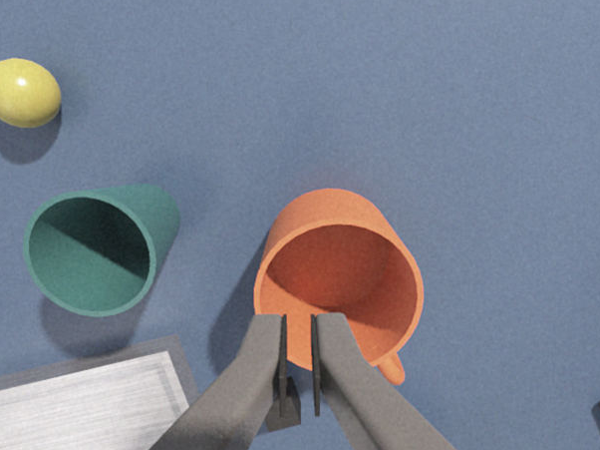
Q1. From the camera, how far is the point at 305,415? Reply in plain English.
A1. Along the camera's viewing axis, the point at 305,415 is 0.334 metres out.

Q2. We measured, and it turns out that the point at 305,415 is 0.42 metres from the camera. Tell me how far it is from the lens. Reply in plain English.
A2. Measured from the camera, the point at 305,415 is 0.42 metres away.

